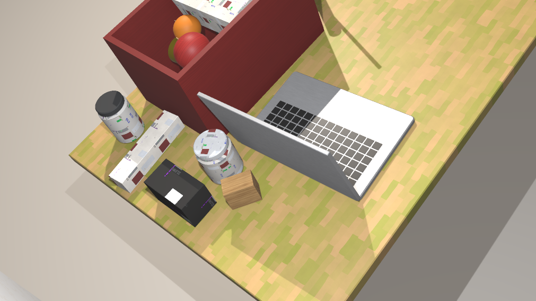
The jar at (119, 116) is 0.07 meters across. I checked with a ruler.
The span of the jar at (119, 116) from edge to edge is 0.07 meters.
